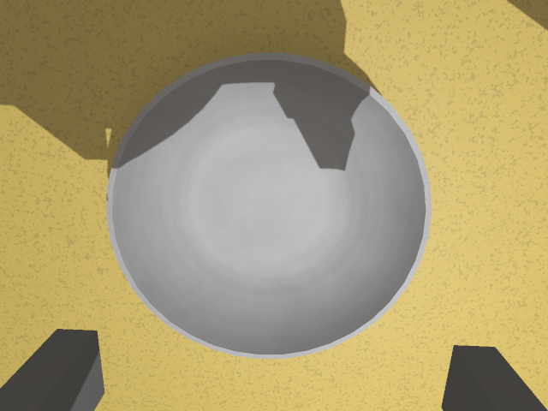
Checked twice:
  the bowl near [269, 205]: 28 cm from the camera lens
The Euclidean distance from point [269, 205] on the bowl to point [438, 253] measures 14 cm.
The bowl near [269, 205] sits 28 cm from the camera.
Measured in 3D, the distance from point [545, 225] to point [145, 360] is 34.4 cm.
